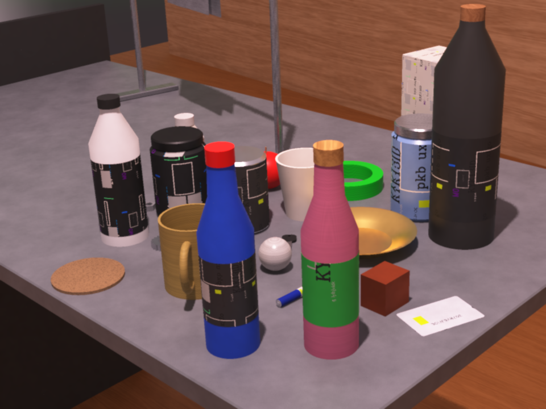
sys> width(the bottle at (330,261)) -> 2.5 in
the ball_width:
1.8 in
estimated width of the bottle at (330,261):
2.5 in
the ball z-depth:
45.4 in
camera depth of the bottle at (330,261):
36.4 in
